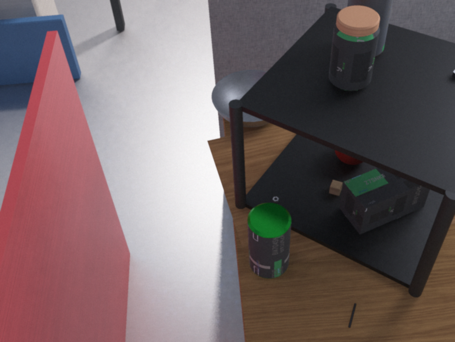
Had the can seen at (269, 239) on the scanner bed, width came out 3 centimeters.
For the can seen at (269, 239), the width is 3 centimeters.
